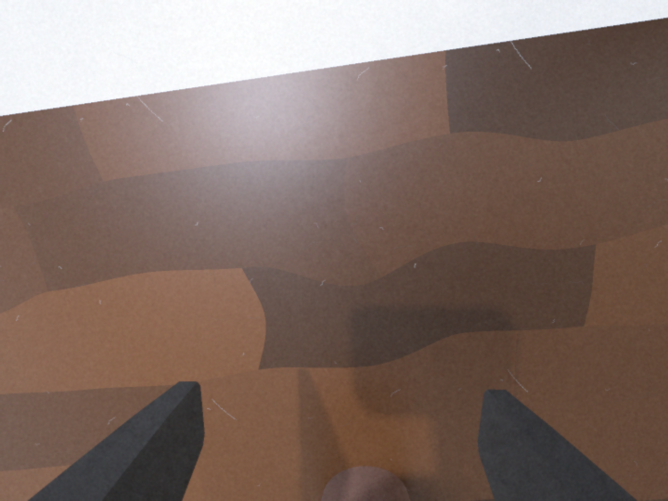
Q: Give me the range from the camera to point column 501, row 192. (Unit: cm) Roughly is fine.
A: 18
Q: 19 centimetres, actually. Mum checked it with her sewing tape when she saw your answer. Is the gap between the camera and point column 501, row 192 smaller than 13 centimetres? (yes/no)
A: No
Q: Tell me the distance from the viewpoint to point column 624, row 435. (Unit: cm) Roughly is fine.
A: 23
